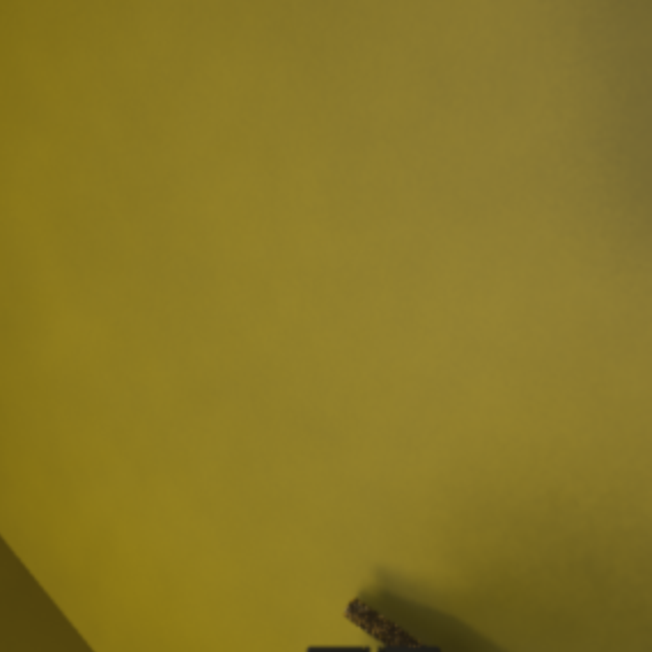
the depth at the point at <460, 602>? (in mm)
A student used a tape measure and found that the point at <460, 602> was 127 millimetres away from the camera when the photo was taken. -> 127 millimetres.
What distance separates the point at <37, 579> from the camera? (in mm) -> 215 millimetres.
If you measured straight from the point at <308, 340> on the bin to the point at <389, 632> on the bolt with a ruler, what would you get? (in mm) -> 48 millimetres.
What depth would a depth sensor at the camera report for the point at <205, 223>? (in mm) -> 138 millimetres.
